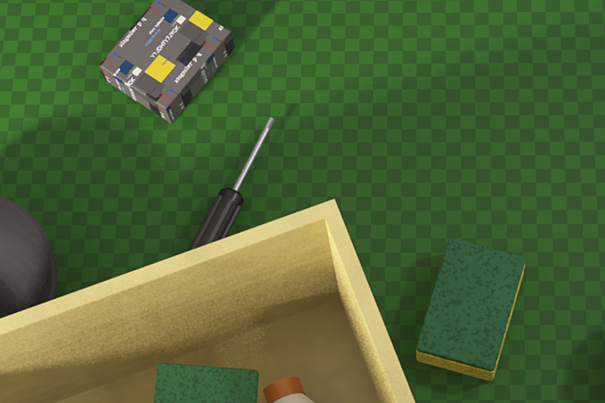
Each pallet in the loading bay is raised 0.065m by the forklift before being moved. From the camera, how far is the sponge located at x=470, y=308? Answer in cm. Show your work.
True size ≈ 10.0 cm
Opposite edges: (452, 370), (487, 246)
Size in pixels = √((487 - 452)² + (370 - 246)²) = 129 px
Focal length ≈ 1490 px
Distance = focal length × true size / size in pixels = 1490 × 10.0 / 129 = 115.5 cm
